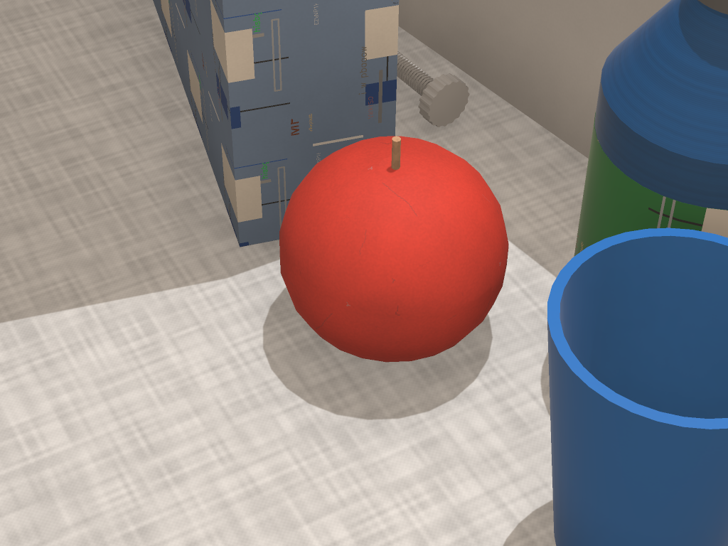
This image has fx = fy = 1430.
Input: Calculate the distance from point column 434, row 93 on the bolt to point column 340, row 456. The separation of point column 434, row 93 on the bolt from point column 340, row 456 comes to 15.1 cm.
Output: 15.1 cm
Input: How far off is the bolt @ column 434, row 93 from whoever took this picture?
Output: 49.1 cm
